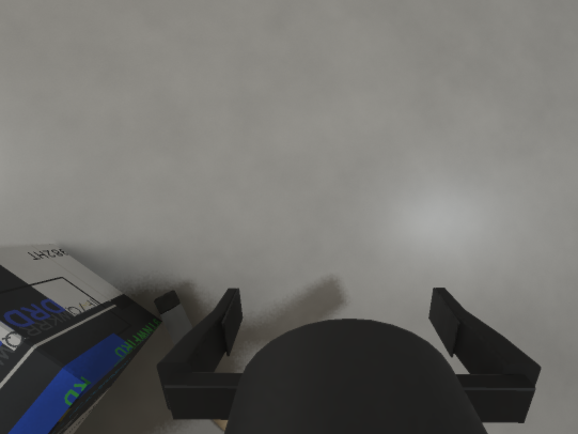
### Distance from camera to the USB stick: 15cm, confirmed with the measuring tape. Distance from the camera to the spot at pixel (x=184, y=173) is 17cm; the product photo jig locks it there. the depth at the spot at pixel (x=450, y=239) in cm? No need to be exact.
That's 18cm.

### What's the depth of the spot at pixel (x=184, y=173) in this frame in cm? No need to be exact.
17cm, going by the figure you gave.

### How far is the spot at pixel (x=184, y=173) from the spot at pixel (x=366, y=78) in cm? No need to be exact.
Straight line: 14cm.

